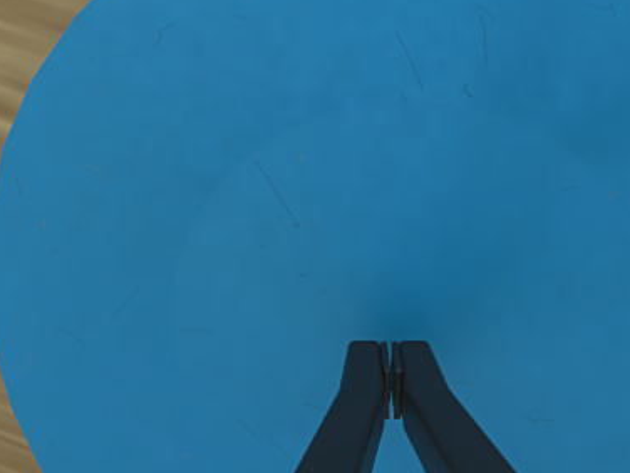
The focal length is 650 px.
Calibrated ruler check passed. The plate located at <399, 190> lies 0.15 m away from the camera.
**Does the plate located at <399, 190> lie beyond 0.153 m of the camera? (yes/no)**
No

